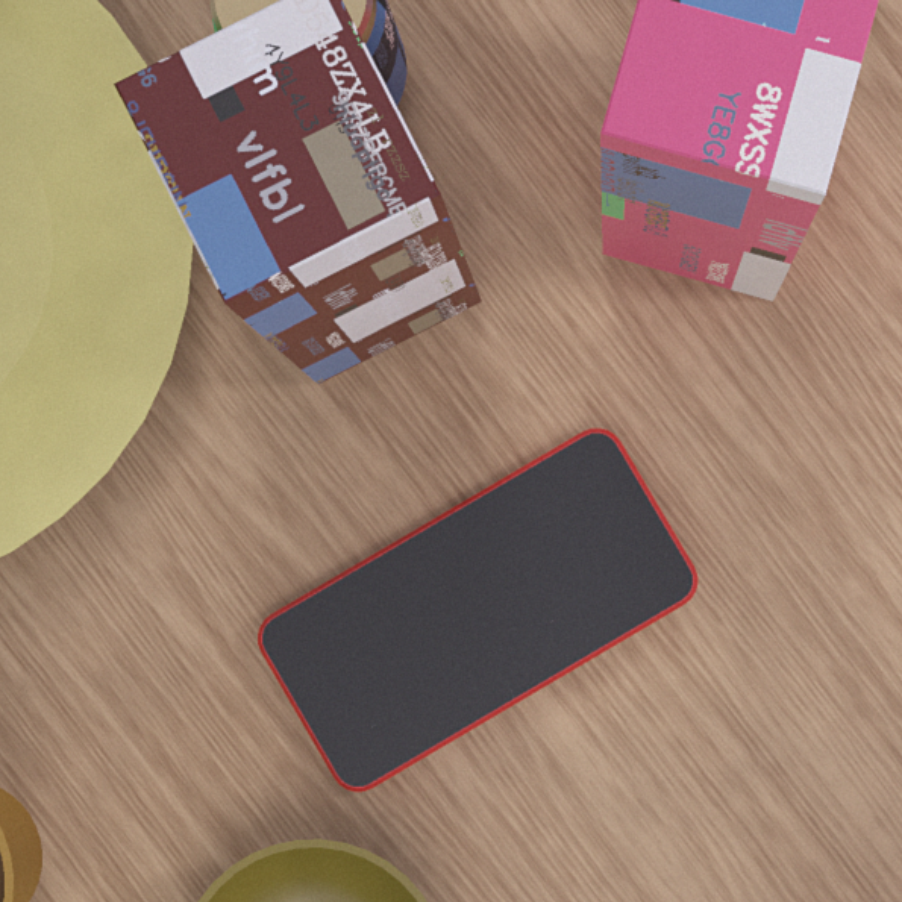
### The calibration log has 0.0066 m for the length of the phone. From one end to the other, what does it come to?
That 0.0066 m doesn't fit this picture. I'd estimate 0.157 m.

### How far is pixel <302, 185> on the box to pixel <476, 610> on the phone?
0.234 m

